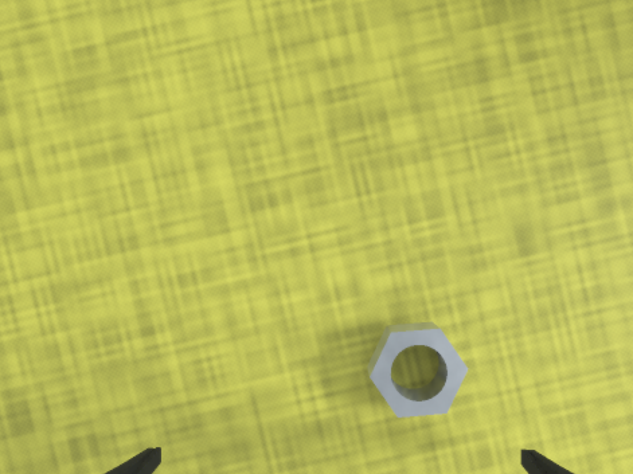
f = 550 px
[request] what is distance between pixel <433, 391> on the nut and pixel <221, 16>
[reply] around 136 mm
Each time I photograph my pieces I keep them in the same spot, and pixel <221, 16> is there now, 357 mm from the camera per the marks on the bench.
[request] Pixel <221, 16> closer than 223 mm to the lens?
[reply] no
